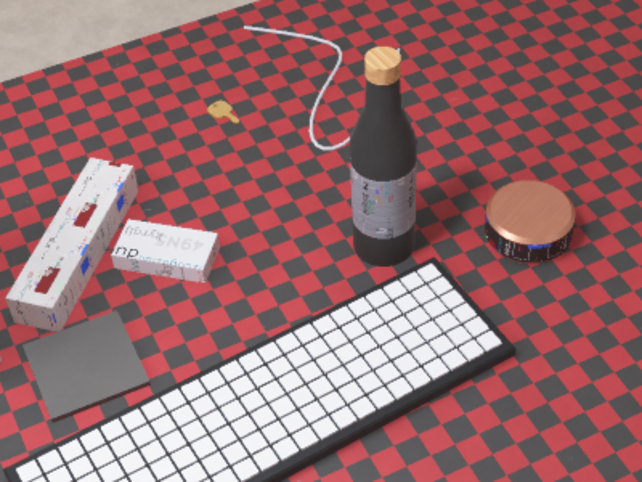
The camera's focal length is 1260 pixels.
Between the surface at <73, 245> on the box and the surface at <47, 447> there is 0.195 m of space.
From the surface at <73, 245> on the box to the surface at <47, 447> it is 0.195 m.
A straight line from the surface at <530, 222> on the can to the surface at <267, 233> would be 0.239 m long.
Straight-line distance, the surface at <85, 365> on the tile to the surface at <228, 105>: 0.338 m.
